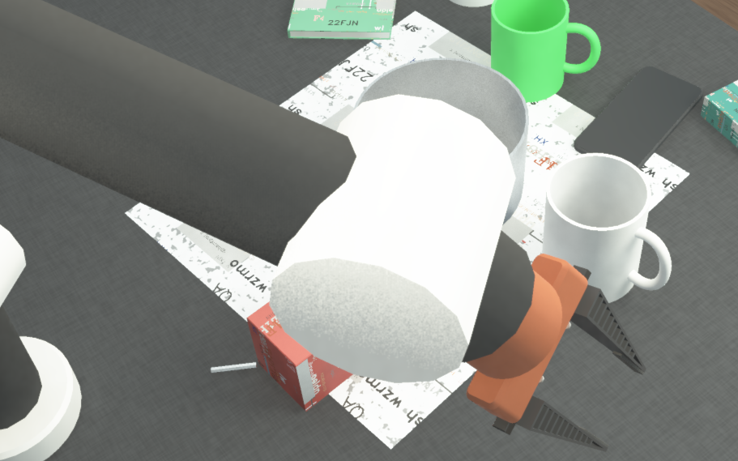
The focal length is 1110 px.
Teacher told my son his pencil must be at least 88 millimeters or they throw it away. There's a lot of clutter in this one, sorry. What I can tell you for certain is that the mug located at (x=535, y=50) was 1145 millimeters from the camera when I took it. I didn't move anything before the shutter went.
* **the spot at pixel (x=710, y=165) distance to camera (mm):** 1126
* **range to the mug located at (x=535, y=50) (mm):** 1145
